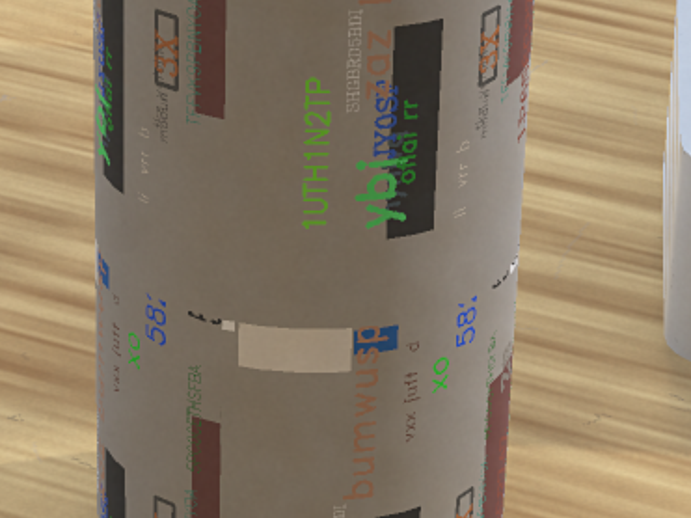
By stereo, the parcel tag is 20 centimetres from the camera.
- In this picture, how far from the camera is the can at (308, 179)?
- 45.6 centimetres
